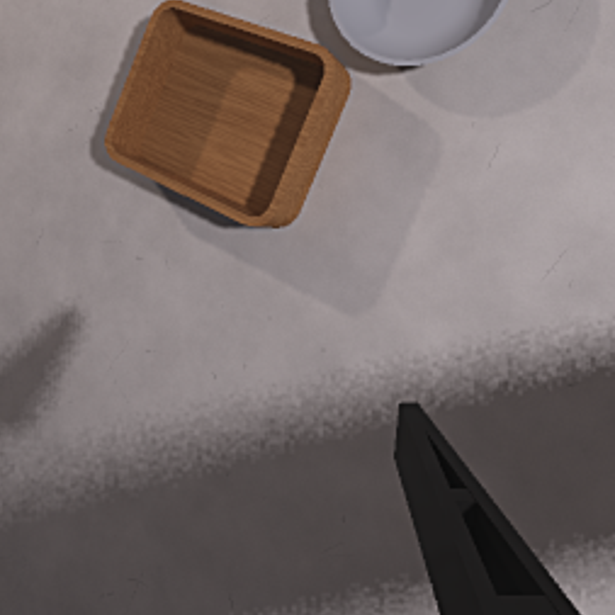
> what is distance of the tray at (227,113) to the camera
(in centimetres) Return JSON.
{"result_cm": 35.5}
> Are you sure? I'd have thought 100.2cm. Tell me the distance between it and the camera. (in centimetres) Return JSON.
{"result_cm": 35.5}
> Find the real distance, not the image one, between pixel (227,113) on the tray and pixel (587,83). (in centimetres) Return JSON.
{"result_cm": 19.8}
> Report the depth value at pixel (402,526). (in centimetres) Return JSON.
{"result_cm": 35.1}
